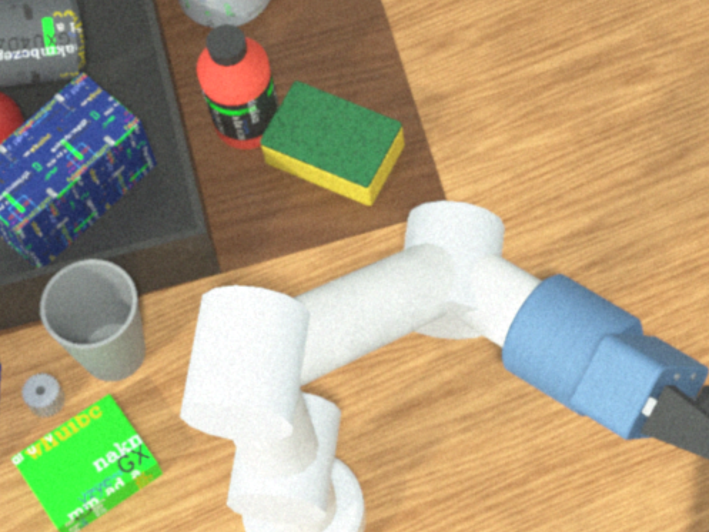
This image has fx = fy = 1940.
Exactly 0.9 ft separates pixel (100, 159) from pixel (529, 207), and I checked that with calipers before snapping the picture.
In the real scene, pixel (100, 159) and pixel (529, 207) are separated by 0.9 ft, point to point.
